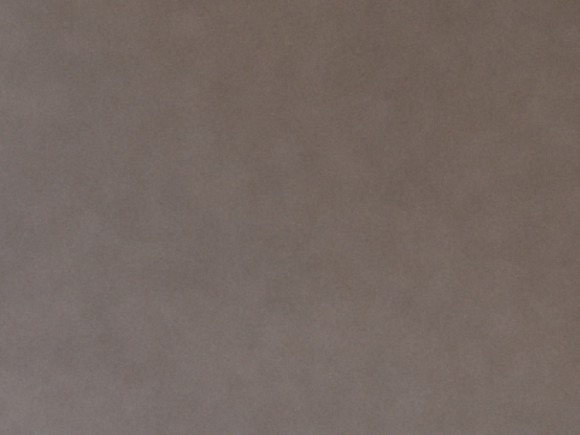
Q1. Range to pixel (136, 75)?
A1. Roughly 1.45 metres

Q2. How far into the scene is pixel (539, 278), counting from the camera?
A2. Roughly 1.43 metres

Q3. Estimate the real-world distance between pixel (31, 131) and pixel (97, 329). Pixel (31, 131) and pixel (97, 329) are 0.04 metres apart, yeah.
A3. 0.04 metres

